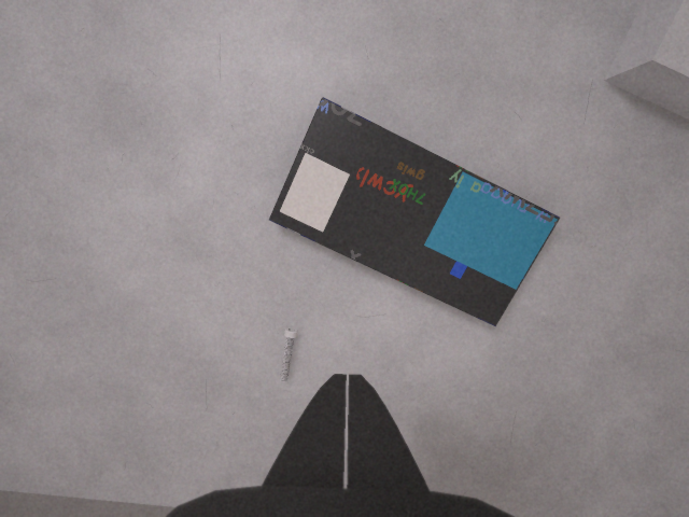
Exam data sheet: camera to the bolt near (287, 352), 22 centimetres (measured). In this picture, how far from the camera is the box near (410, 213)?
19 centimetres
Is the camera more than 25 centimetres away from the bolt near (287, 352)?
Nope
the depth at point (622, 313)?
22 centimetres
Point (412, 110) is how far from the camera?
20 centimetres
